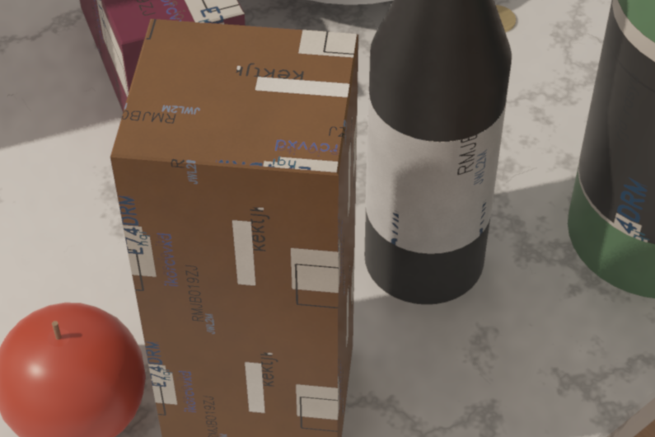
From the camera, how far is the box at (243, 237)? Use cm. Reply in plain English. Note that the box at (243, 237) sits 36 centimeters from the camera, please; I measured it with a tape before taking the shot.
No need to estimate: it's 36 cm.

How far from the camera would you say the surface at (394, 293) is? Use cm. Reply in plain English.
That's 49.7 cm.

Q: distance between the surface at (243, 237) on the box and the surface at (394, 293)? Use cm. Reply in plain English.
It comes to 14.6 cm.

